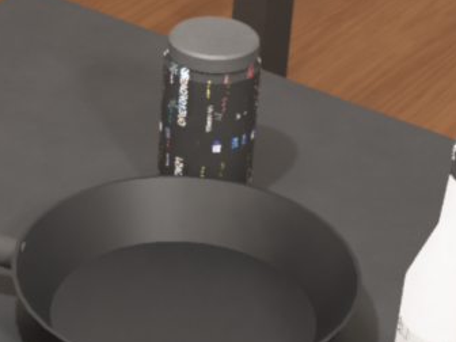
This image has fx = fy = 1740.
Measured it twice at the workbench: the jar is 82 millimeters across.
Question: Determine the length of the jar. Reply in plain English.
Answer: It's 139 millimeters long.

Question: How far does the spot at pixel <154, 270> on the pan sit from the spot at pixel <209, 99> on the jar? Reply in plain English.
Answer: Straight line: 154 millimeters.

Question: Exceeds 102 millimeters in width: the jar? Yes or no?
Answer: no

